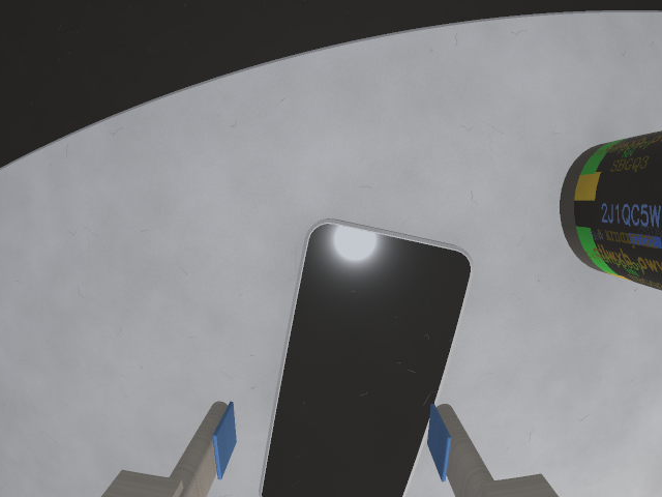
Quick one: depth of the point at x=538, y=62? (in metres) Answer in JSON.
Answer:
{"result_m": 0.177}
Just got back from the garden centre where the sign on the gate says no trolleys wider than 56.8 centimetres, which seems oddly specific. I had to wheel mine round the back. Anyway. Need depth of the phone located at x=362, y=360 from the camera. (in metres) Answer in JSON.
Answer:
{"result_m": 0.188}
